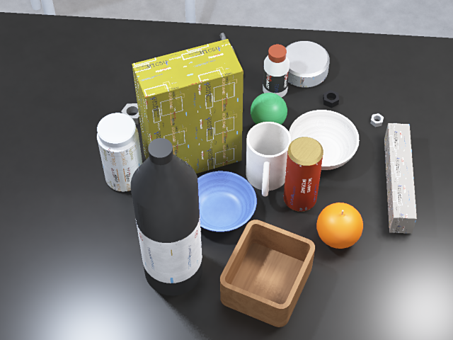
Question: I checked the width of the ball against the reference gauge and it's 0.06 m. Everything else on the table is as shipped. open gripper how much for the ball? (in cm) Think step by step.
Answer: Physical size = 6.0 cm (from the question)
Answer: 6.0 cm
